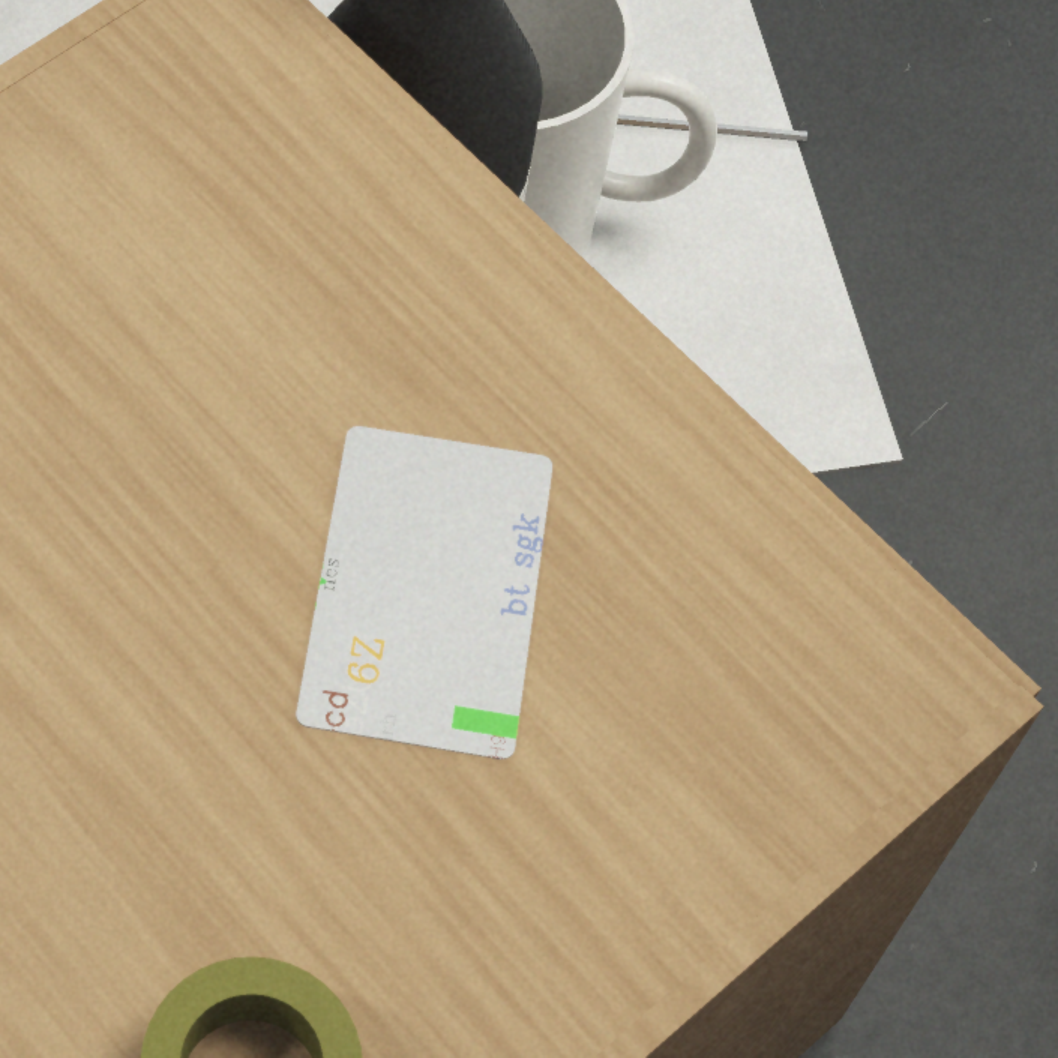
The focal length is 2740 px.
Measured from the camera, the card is 69 centimeters away.
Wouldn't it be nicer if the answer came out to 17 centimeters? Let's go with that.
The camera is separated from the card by 69 centimeters.
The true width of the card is 5 centimeters.
